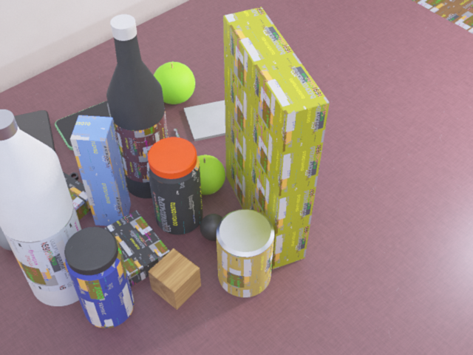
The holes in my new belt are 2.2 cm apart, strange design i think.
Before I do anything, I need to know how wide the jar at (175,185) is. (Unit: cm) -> 6.8 cm
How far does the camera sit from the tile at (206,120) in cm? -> 106.4 cm
